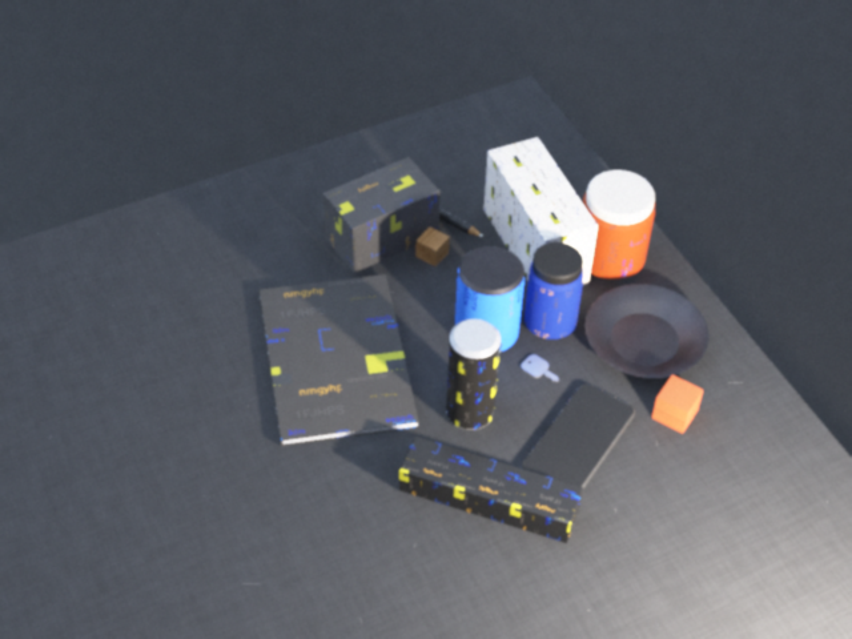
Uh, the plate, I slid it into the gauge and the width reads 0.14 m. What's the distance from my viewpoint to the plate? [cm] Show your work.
Physical span = 14.0 cm (from the question)
Edges: (586, 330), (707, 330)
Span in the image = 707 − 586 = 121 px
Focal length ≈ 1440 px
Distance from the camera = focal length × physical span ÷ span in the image = 1440 × 14.0 ÷ 121 = 166.6 cm
